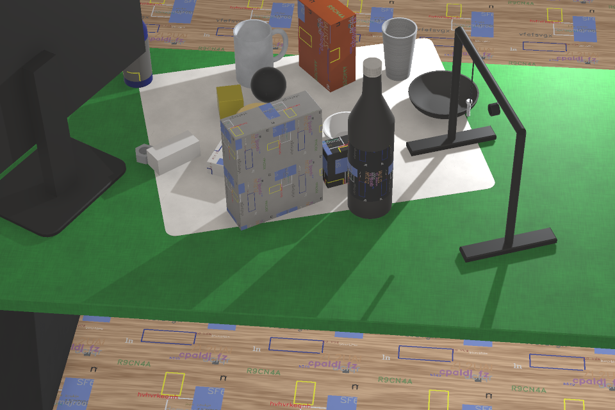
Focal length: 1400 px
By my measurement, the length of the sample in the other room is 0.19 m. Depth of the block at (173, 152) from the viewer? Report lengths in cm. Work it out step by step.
True size ≈ 9.7 cm
Edges: (149, 164), (198, 140)
Size in pixels = √((198 − 149)² + (164 − 140)²) = 55 px
Depth = focal length × true size / size in pixels = 1400 × 9.7 / 55 = 246.9 cm
